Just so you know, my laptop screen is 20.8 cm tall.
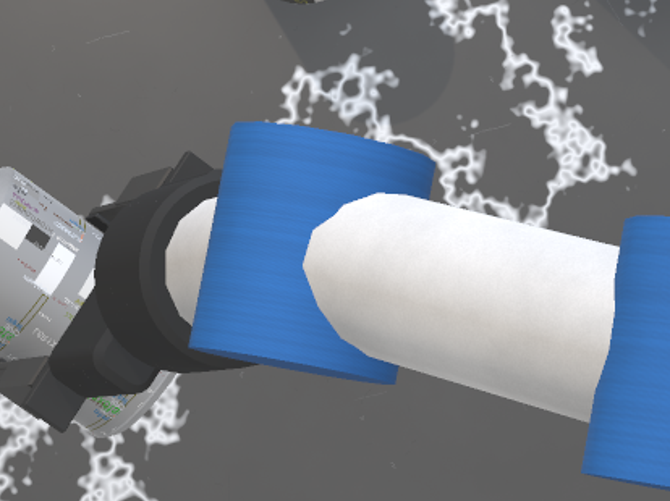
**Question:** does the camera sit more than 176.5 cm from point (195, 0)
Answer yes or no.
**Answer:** no

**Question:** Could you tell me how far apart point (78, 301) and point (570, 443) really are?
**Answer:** 32.5 cm

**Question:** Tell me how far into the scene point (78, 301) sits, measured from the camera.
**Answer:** 112.9 cm

